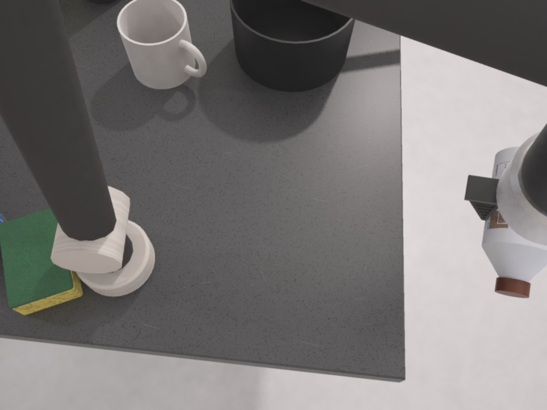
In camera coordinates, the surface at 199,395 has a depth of 1.256 meters.
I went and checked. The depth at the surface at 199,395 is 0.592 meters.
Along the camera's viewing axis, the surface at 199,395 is 0.592 meters out.
